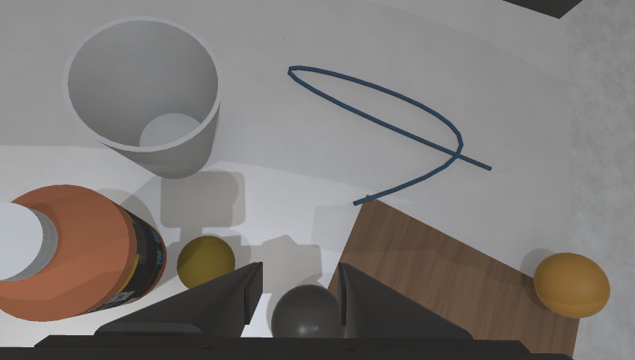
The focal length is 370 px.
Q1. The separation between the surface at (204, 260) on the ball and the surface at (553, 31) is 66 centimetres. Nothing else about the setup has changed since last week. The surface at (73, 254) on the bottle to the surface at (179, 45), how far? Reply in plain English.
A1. 20.4 centimetres

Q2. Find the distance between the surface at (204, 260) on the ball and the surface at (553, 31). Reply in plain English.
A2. It comes to 66 centimetres.

